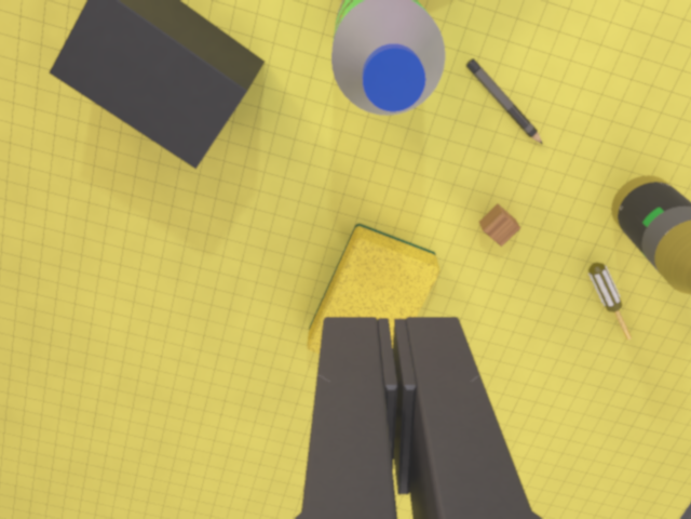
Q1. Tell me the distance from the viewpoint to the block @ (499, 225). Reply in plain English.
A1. The block @ (499, 225) sits 543 millimetres from the camera.

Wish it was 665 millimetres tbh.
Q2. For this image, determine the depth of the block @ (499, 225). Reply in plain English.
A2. The z-distance from the camera to the block @ (499, 225) is 543 millimetres.

